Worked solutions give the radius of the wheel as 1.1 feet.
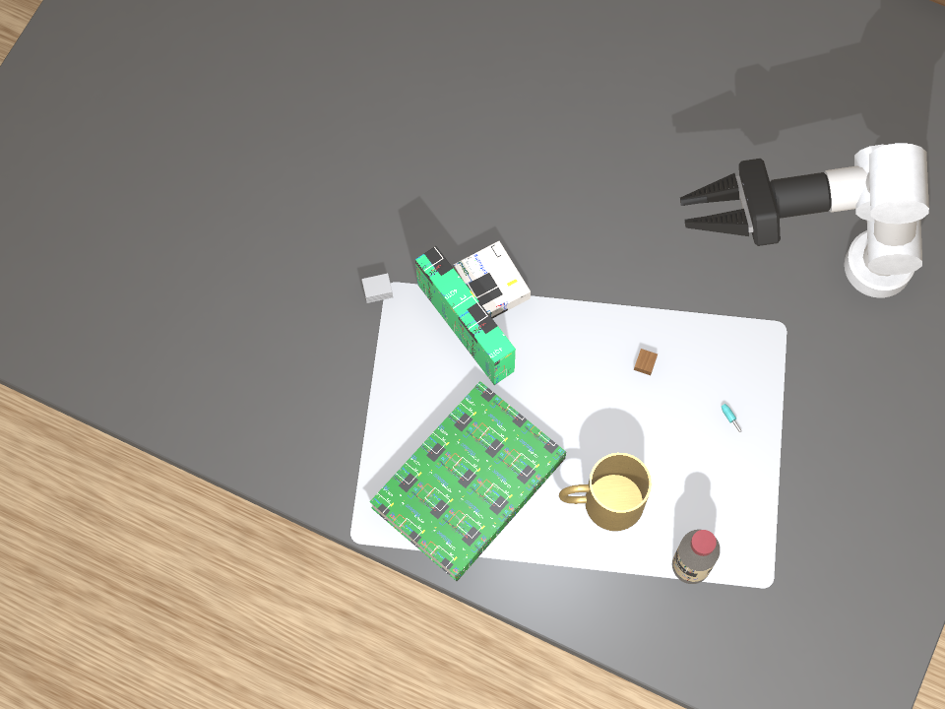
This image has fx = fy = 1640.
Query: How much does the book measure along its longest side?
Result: Roughly 0.7 feet.
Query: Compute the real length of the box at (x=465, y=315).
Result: close to 0.6 feet
